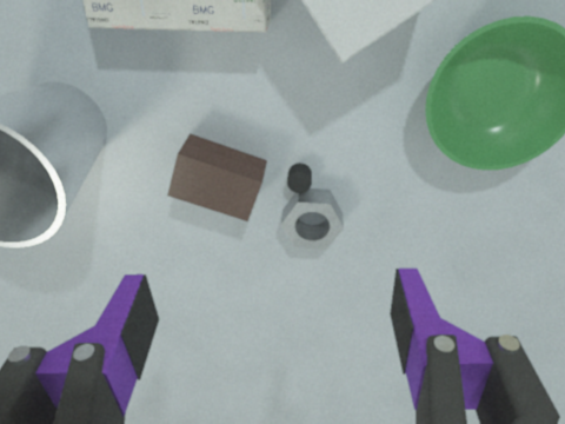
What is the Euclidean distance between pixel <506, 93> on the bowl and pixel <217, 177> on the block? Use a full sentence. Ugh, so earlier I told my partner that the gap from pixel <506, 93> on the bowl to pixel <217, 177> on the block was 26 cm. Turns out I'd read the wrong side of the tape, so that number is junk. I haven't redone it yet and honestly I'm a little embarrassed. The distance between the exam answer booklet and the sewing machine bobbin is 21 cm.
Between pixel <506, 93> on the bowl and pixel <217, 177> on the block, the distance is 19 cm.
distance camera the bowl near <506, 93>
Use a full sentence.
The camera sees the bowl near <506, 93> at a depth of 27 cm.
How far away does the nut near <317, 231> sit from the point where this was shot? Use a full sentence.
The depth of the nut near <317, 231> is 33 cm.
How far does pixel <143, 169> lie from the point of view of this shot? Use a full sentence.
The distance between the lens and pixel <143, 169> is 33 cm.
